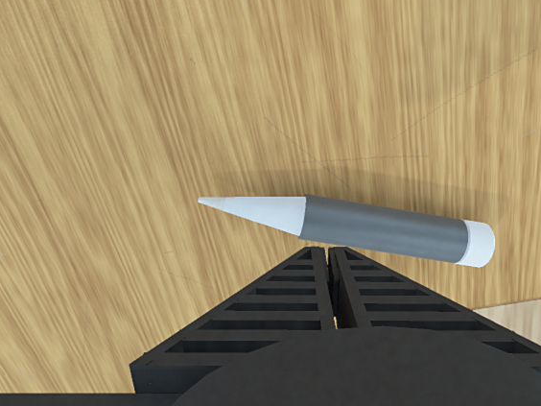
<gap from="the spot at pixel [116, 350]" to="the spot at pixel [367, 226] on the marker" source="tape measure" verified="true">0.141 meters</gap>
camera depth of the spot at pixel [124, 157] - 0.153 meters
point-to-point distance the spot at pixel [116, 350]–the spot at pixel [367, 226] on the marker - 0.141 meters
